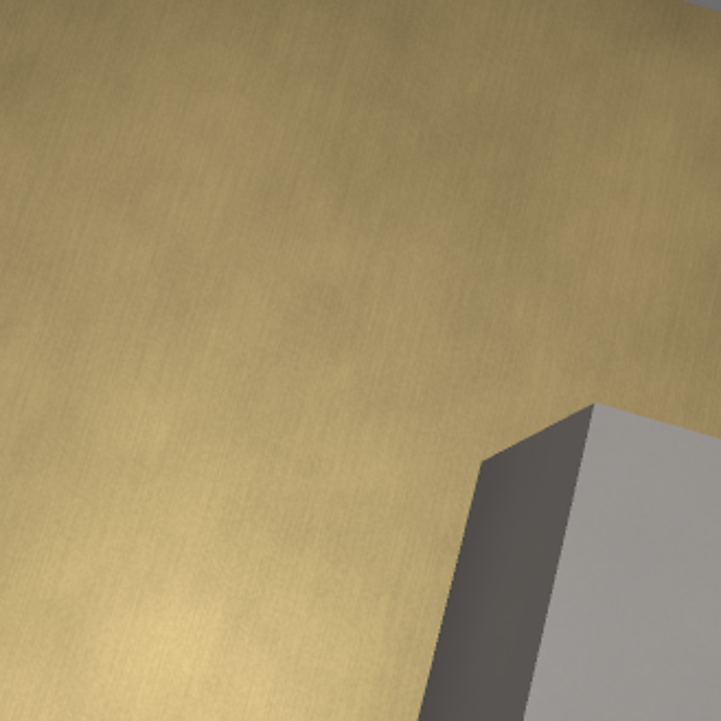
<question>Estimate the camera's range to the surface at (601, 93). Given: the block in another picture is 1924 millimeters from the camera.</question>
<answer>220 millimeters</answer>
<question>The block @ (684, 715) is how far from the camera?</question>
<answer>120 millimeters</answer>
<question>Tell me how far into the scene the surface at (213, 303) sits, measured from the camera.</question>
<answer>202 millimeters</answer>
